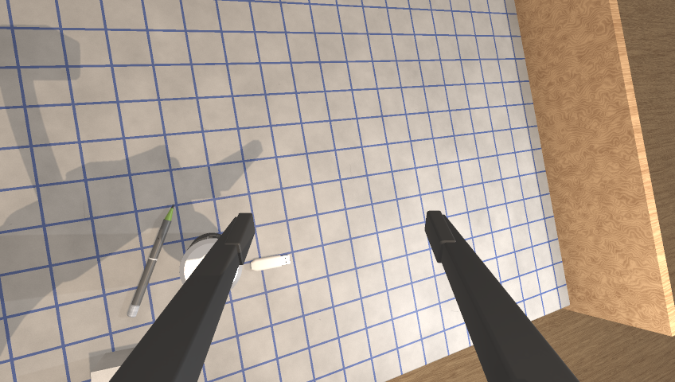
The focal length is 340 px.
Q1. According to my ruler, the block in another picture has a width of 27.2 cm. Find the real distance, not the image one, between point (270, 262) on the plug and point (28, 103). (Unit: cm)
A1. About 32.1 cm, straight-line.

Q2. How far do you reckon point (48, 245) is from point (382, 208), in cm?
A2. 41.1 cm or so.

